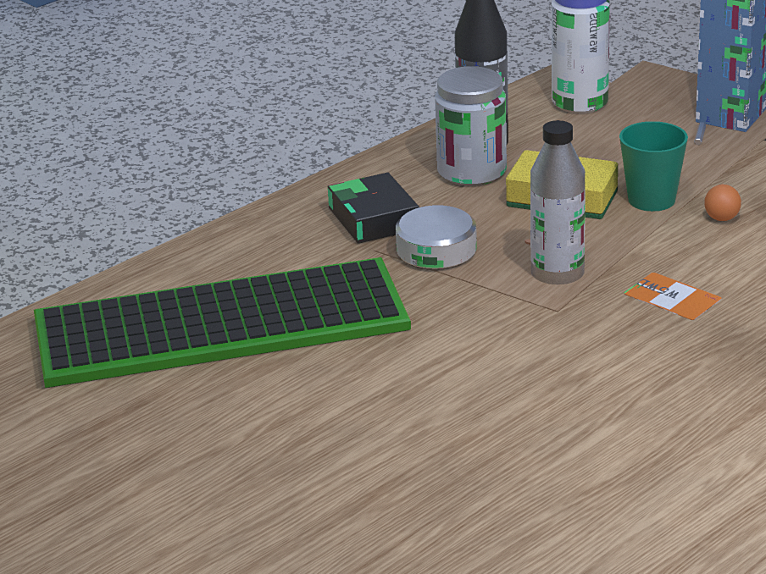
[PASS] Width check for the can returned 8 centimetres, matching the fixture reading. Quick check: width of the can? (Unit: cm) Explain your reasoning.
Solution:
Physical size ≈ 8.0 cm, as given
There's nothing to calculate: the width is 8.0 cm.
